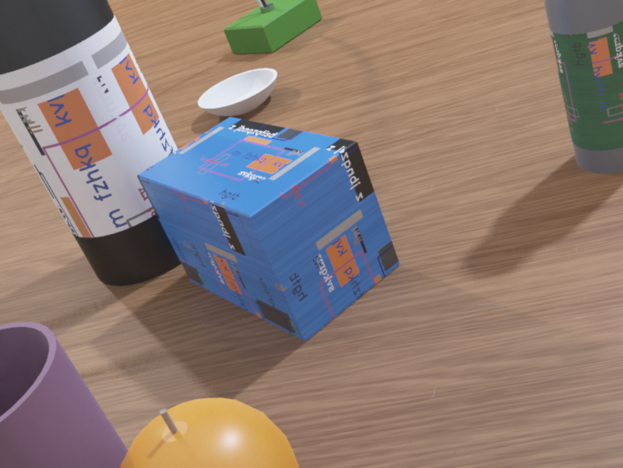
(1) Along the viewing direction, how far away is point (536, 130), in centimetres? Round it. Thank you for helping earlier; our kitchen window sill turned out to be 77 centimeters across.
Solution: About 53 centimeters
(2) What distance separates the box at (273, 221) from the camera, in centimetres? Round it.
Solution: About 39 centimeters
